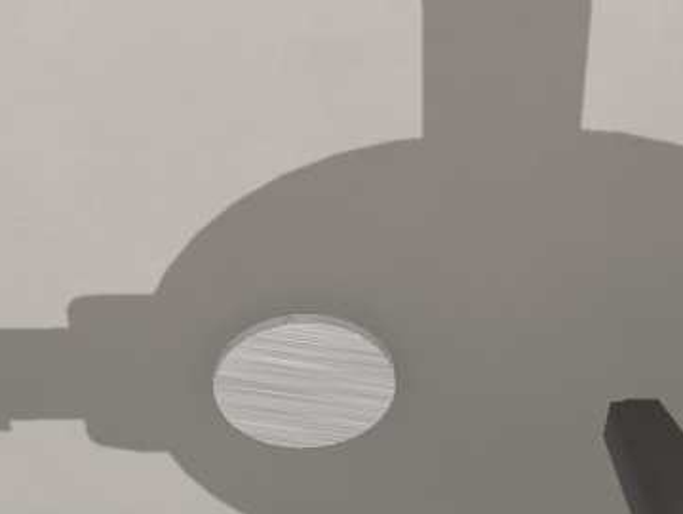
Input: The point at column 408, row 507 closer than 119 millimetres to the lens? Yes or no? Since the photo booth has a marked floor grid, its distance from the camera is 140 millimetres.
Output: No
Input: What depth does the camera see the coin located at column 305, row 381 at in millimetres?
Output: 122 millimetres
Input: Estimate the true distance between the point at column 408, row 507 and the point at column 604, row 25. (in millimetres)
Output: 66 millimetres
